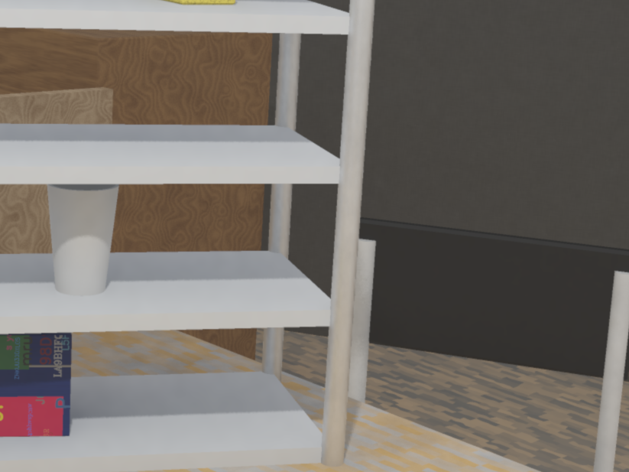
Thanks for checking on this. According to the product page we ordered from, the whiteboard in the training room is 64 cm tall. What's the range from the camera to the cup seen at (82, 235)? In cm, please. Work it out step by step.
Physical size: about 5.4 cm
Edges: (51, 239), (111, 239)
Size in the image = 111 - 51 = 60 px
Focal length: about 1500 px
Depth = focal length * physical size / size in the image = 1500 * 5.4 / 60 = 135.0 cm
